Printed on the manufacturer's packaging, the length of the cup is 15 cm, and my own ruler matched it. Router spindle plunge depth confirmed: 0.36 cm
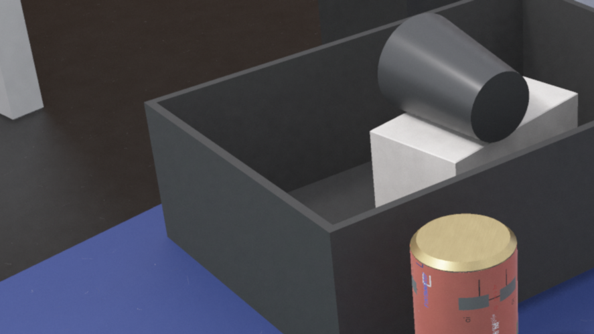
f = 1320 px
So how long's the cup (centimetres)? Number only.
15
